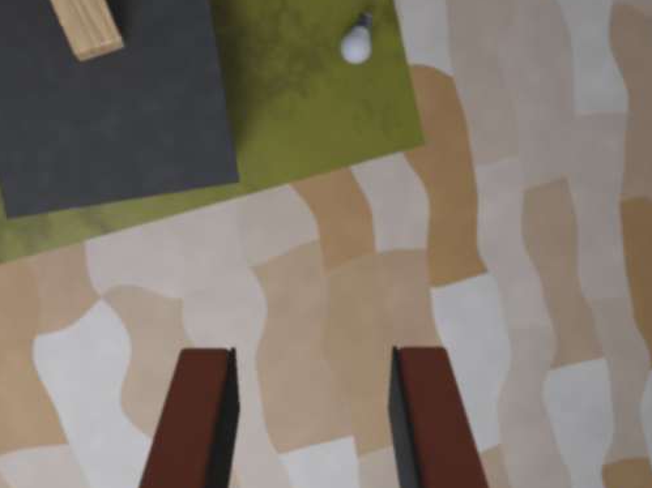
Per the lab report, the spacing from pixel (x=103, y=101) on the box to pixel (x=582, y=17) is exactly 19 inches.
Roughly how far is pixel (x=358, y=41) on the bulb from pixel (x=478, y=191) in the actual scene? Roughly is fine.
8 inches
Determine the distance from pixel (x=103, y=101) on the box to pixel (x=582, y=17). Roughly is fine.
19 inches
